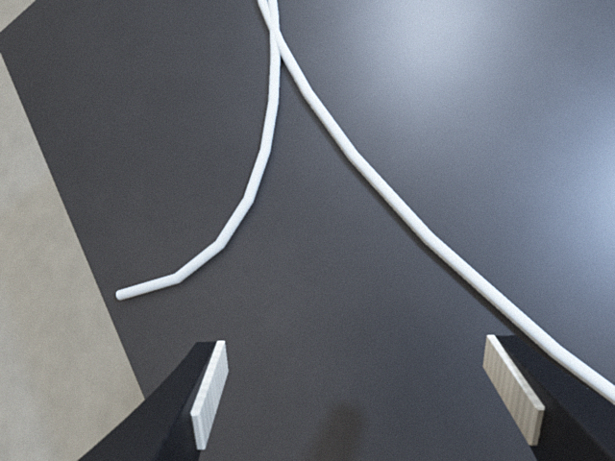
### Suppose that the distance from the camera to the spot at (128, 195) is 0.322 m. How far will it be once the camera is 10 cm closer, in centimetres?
22.2

